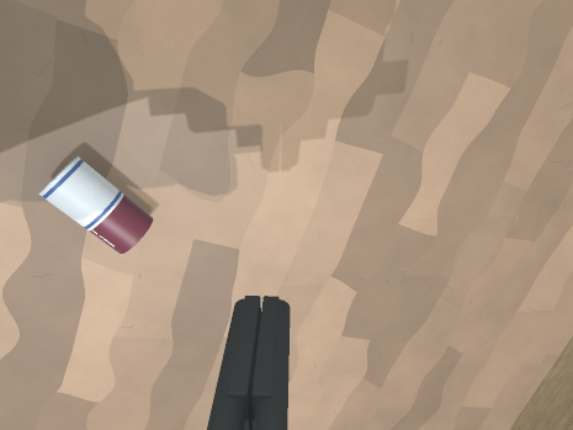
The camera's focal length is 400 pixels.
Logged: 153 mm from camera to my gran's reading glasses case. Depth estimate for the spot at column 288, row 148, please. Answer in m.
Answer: About 0.238m.
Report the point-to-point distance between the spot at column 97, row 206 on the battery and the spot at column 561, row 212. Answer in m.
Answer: About 0.328m.
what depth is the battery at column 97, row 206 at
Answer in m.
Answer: About 0.202m.
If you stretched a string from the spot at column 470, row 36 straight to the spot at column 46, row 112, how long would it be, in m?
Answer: About 0.24m.
